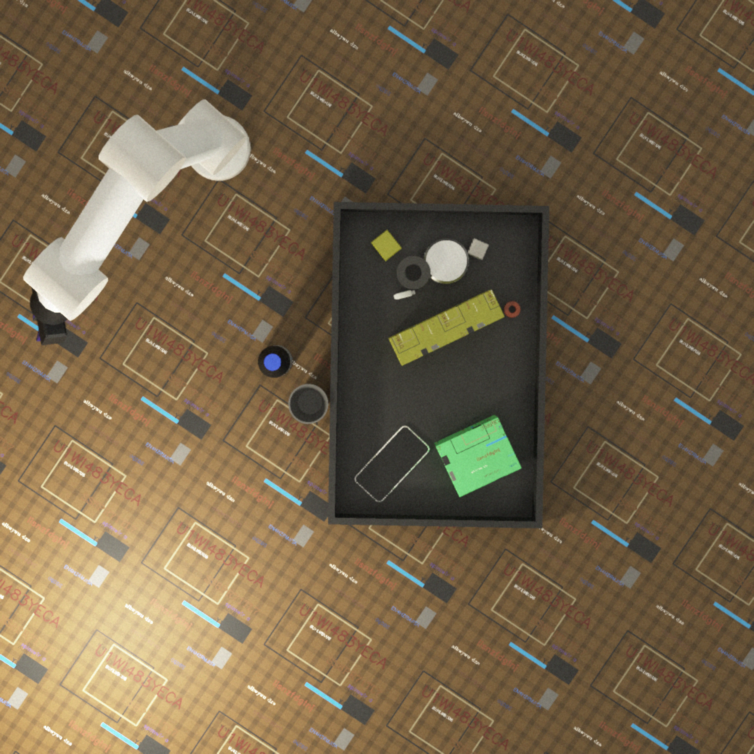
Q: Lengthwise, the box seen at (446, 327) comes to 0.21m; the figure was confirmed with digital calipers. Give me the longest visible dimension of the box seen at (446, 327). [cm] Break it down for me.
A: Actual span = 21.0 cm, as given
Answer: 21.0 cm
